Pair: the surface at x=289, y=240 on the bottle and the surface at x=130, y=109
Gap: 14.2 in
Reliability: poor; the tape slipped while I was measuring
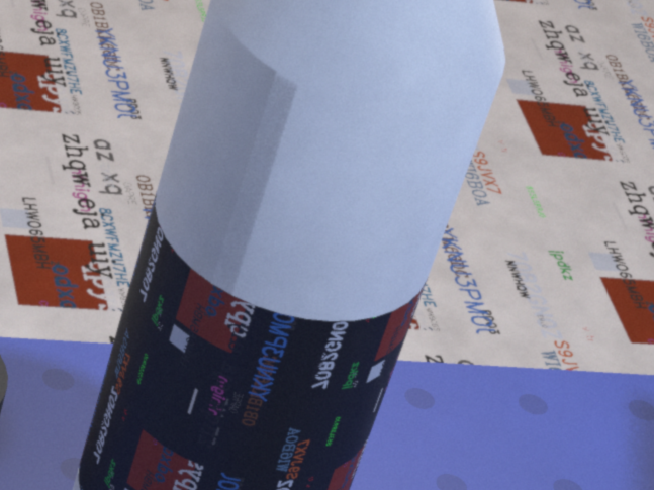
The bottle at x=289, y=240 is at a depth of 28.8 in.
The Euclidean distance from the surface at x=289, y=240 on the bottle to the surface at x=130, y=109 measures 78.4 in.
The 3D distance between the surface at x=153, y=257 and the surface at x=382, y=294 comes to 2.9 in.
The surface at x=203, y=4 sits 114.8 in from the camera.
